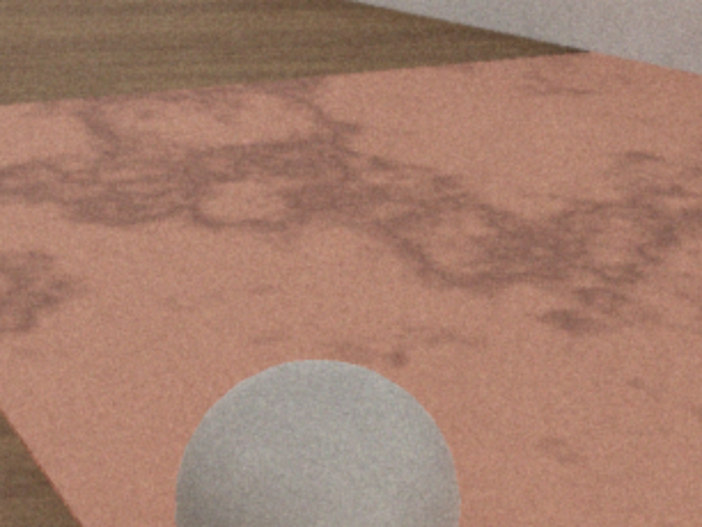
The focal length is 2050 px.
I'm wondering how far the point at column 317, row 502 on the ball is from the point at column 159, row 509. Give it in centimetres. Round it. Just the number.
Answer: 7
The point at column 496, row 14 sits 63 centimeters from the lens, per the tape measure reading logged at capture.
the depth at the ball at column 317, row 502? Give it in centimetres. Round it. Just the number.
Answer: 28
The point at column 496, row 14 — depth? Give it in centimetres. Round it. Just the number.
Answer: 63
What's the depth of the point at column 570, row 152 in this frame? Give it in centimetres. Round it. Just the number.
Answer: 53
